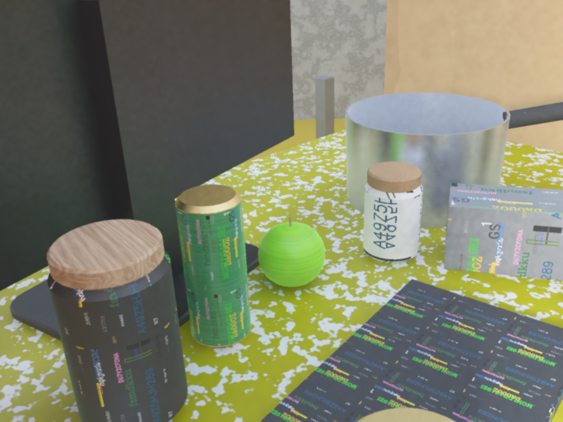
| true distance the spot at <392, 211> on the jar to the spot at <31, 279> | 38.6 cm |
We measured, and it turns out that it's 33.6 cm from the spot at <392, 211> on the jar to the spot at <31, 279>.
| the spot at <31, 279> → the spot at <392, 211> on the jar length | 33.6 cm |
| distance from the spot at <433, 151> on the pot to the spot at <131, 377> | 36.3 cm |
